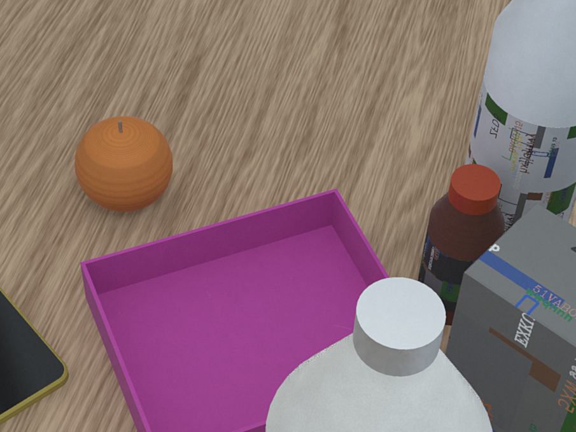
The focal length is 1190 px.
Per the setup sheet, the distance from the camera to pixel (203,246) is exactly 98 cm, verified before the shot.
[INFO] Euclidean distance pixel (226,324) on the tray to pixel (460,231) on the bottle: 20.5 cm
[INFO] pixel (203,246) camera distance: 98 cm
